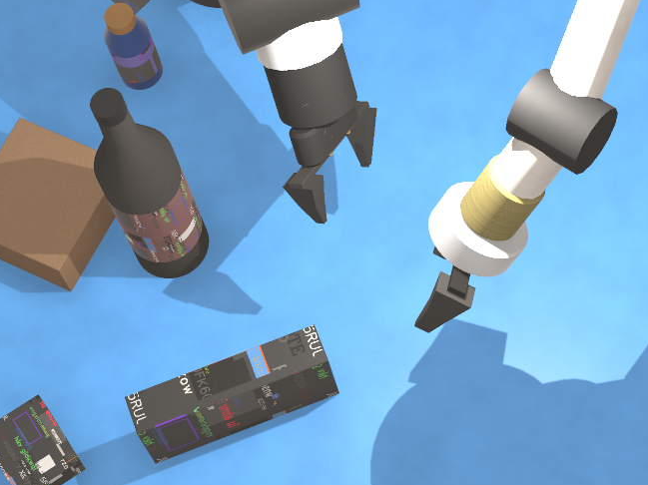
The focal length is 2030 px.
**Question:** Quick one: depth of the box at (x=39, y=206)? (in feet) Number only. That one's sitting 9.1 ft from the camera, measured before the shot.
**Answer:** 9.1

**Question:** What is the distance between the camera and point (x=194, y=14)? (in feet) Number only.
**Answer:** 9.7

